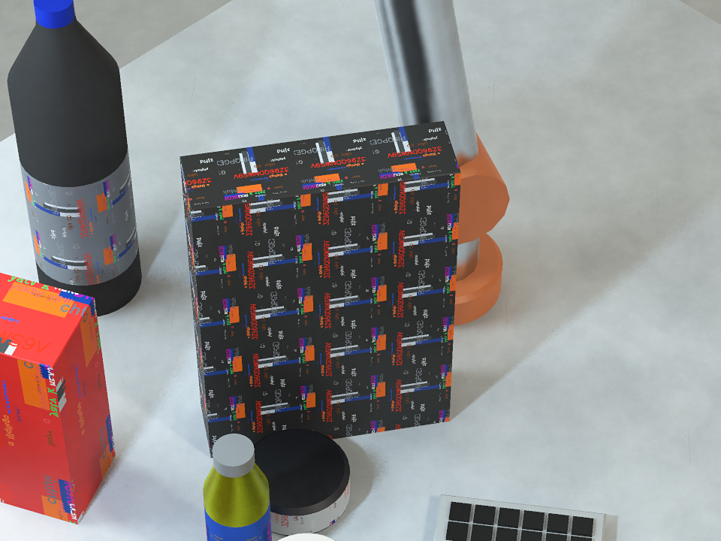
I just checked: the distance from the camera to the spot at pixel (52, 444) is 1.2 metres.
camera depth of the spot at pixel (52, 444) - 1.2 metres
